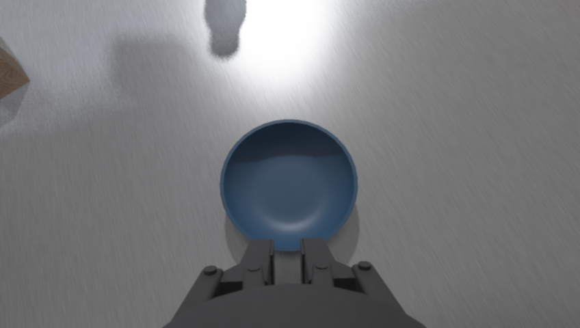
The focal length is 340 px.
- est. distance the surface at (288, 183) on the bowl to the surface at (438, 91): 0.172 m
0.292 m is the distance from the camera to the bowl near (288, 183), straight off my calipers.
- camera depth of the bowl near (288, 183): 0.292 m
